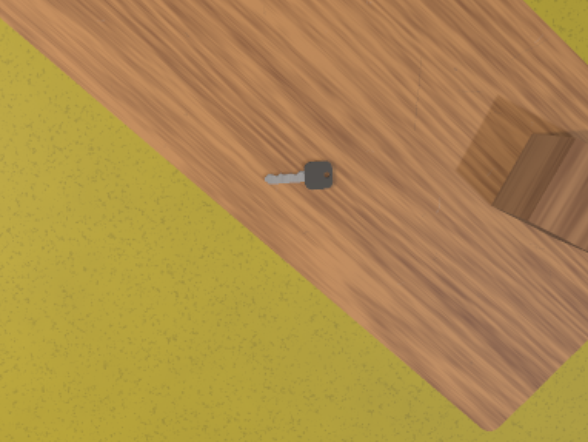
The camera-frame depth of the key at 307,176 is 400mm.
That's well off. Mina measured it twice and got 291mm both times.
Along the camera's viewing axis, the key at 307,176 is 291mm out.
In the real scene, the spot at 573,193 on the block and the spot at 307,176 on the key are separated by 118mm, point to point.
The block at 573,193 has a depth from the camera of 263mm.
